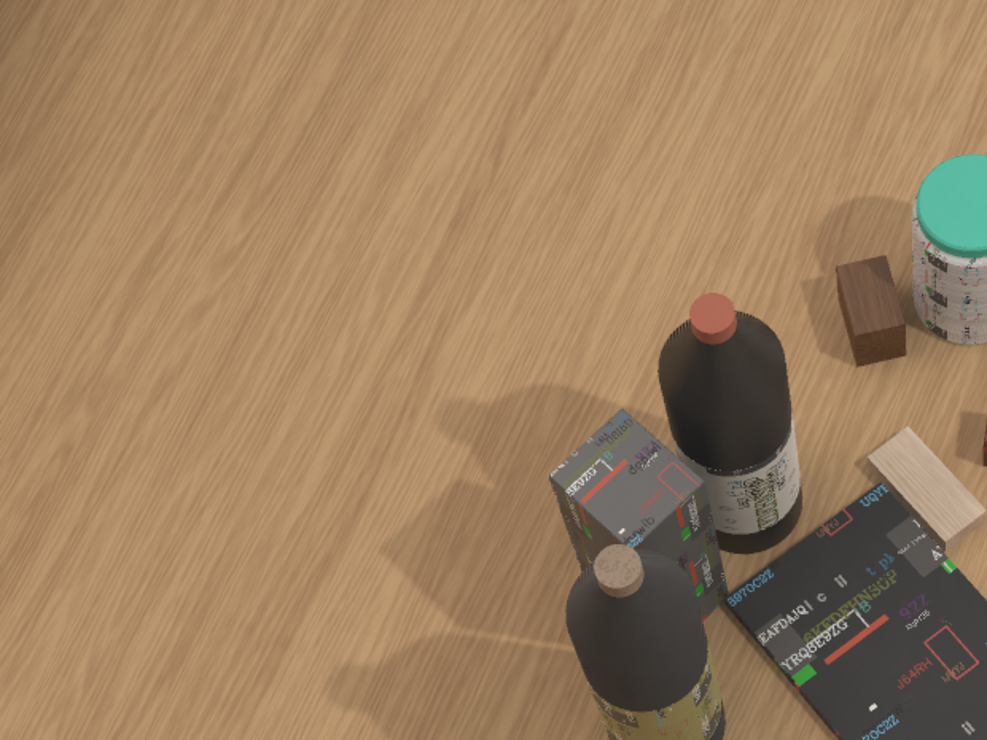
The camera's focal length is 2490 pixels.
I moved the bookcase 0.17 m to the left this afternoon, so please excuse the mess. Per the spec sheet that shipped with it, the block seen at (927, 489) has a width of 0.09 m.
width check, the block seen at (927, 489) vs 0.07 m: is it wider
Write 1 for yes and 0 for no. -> 1
